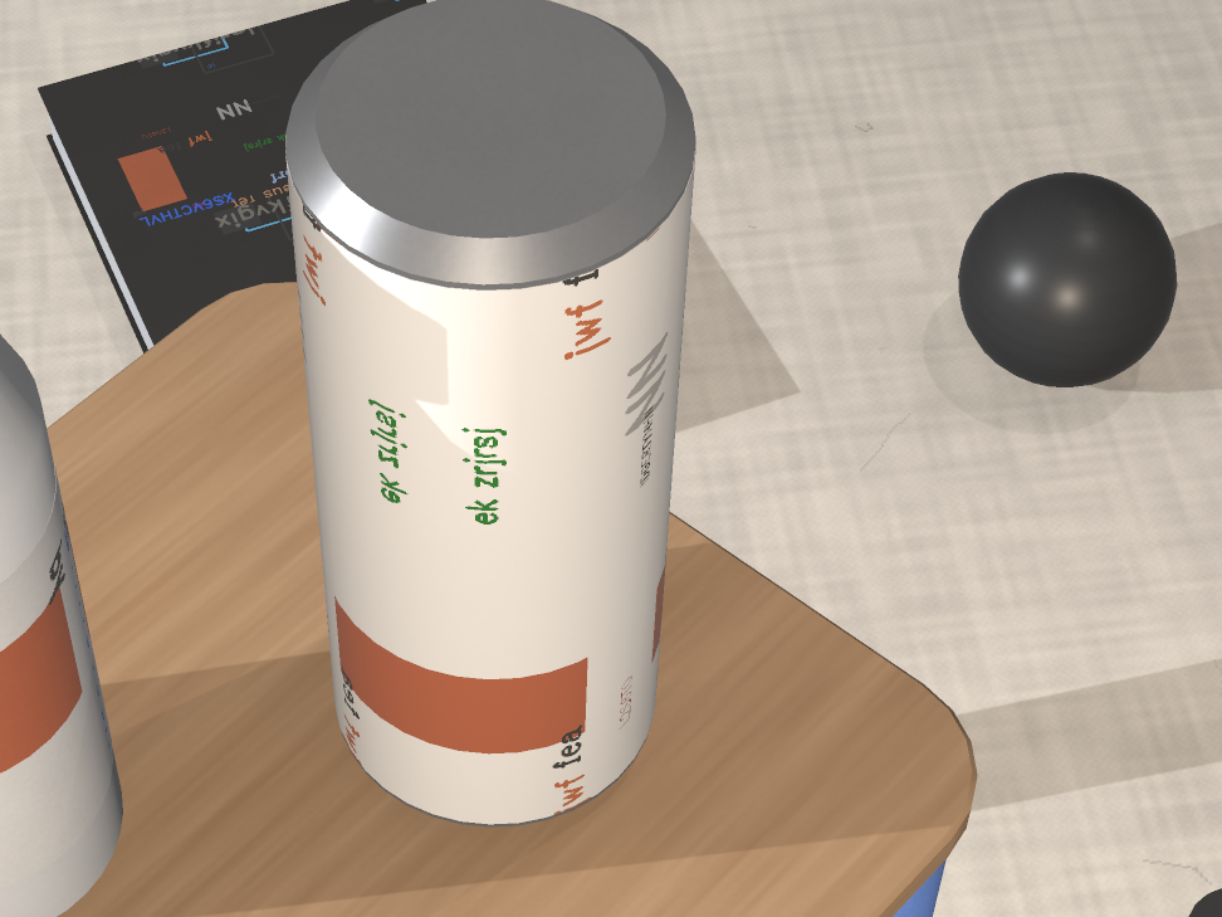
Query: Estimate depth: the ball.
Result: 724mm
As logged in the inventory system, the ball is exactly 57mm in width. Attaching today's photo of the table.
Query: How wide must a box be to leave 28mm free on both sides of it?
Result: 113mm
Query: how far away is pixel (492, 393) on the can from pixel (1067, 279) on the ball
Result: 401mm
